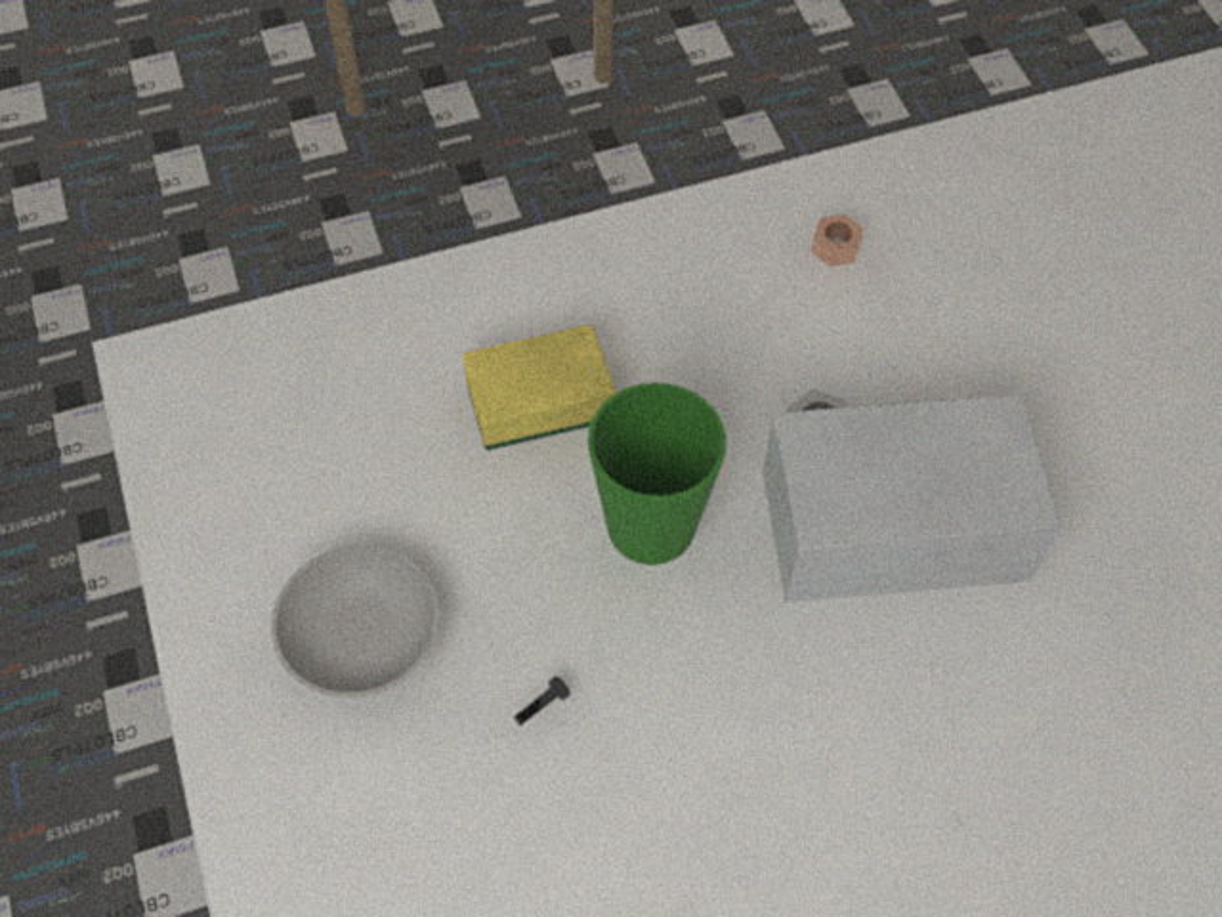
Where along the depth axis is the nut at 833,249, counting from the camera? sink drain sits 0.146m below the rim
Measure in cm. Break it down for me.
Real size ≈ 3.2 cm
Edges: (814, 235), (859, 246)
Size in the image = √((859 - 814)² + (246 - 235)²) = 46 px
Focal length ≈ 1480 px
Depth = focal length × real size / size in the image = 1480 × 3.2 / 46 = 103.0 cm
